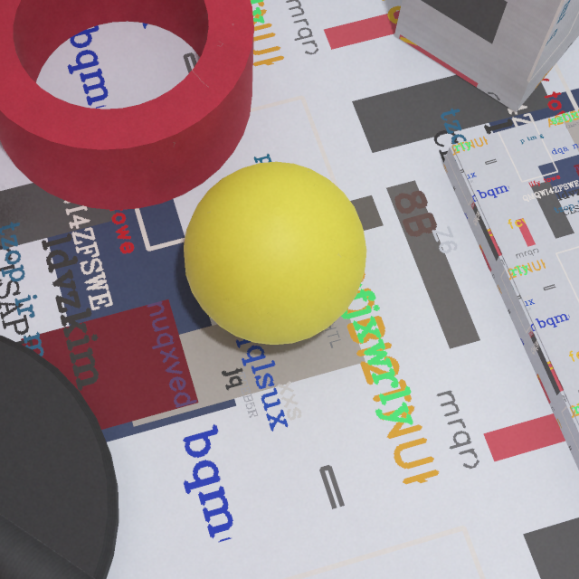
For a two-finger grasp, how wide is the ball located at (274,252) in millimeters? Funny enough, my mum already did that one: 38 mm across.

38

